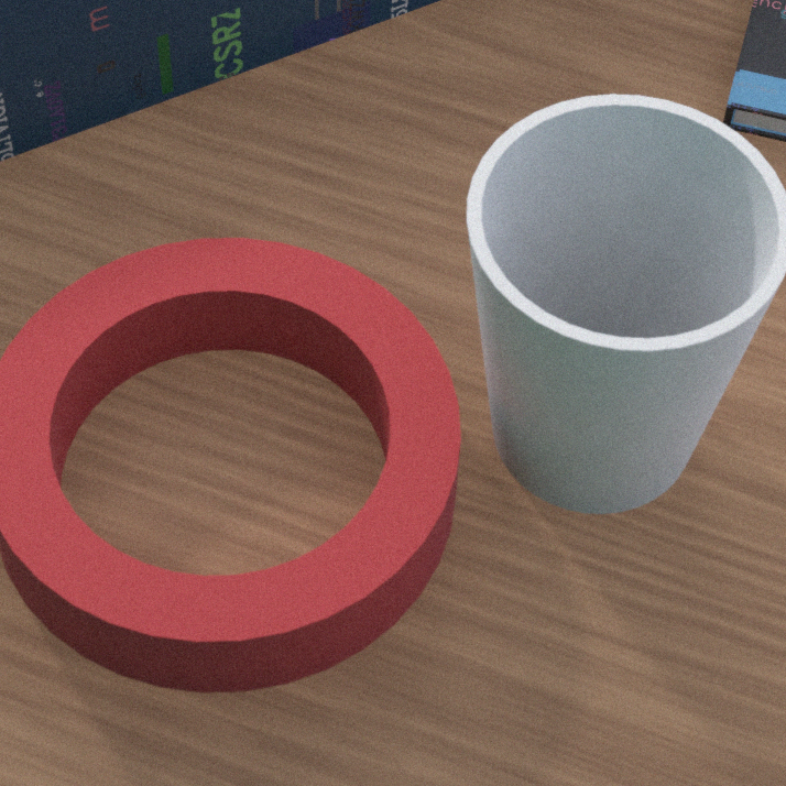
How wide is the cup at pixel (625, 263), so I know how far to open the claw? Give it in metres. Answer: 0.063 m
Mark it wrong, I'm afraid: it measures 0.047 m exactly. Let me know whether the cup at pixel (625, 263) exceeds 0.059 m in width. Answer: no
